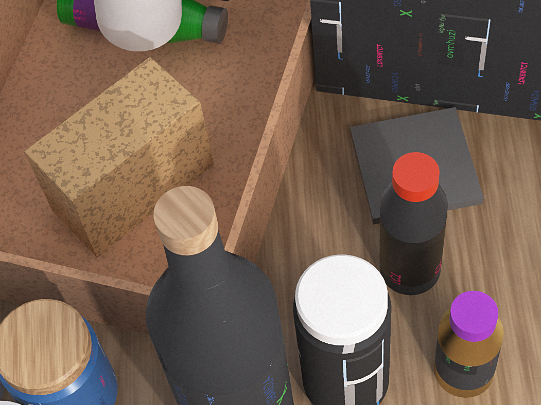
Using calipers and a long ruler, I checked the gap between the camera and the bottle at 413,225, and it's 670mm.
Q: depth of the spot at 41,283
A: about 719mm
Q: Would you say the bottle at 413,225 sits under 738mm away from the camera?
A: yep
